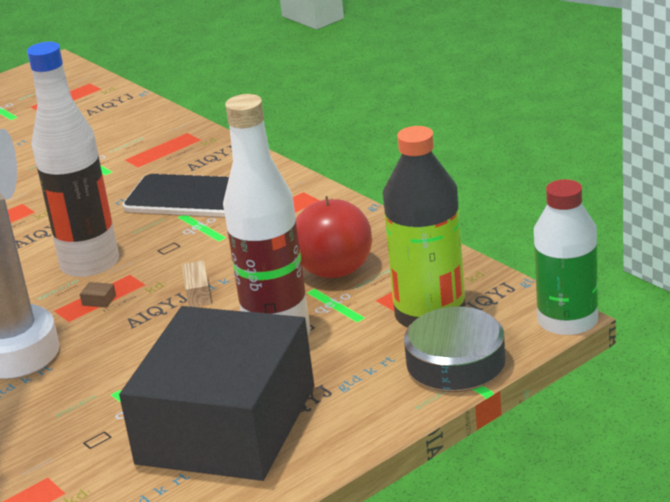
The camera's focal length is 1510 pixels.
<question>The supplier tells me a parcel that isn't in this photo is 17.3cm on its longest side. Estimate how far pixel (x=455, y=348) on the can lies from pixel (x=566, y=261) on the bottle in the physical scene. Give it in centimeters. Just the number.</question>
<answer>12.2</answer>
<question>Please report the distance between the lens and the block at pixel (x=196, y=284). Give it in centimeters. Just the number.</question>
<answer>141.1</answer>
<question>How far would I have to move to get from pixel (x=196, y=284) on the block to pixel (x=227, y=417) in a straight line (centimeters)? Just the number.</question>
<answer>27.4</answer>
